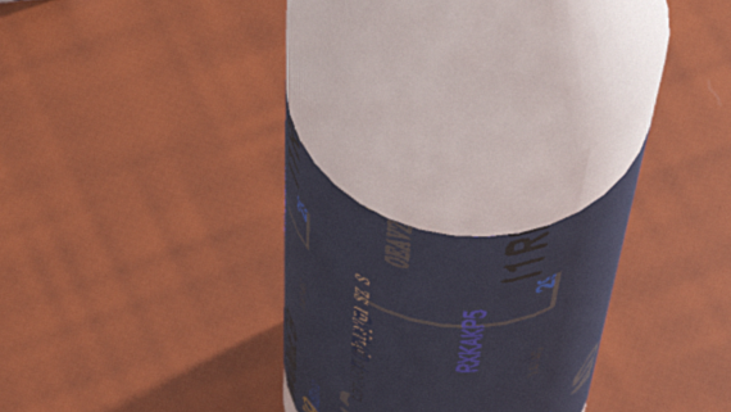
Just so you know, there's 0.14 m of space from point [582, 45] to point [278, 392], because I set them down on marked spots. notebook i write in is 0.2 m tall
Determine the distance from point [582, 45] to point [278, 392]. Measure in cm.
14 cm

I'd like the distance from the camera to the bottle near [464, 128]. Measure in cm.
~33.5 cm

